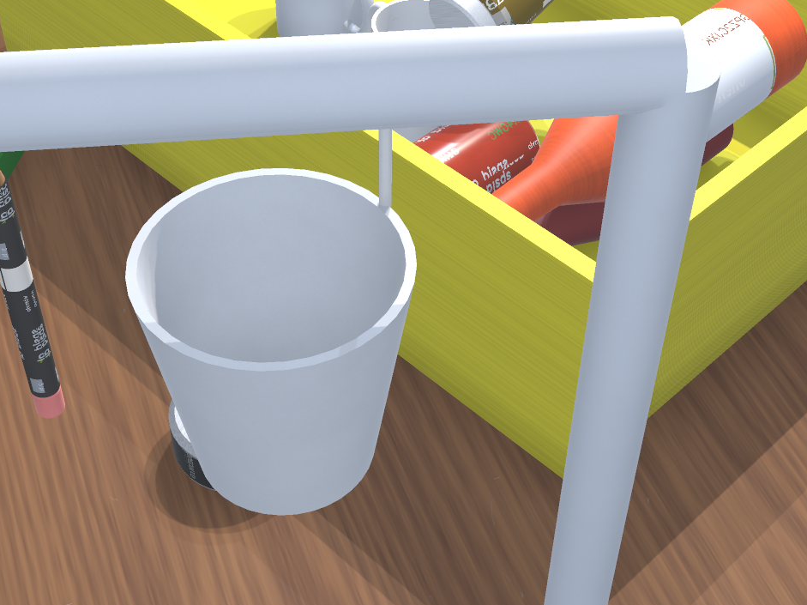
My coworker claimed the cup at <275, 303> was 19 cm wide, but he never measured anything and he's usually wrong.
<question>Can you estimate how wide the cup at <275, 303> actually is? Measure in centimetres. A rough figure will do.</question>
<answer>8 cm.</answer>
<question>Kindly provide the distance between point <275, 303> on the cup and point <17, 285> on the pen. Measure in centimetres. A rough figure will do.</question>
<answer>8 cm.</answer>
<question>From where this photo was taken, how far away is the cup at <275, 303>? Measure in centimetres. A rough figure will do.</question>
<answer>45 cm.</answer>
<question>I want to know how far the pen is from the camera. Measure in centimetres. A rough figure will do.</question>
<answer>41 cm.</answer>
